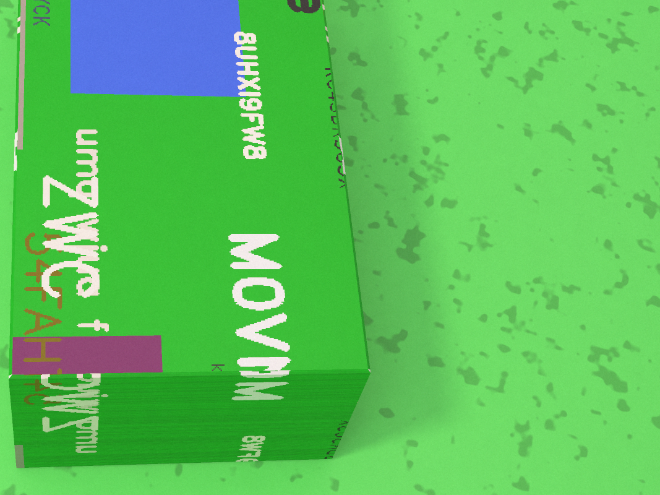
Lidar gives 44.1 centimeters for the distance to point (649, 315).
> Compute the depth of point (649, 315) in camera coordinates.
44.1 centimeters
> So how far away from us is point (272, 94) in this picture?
About 38.5 centimeters
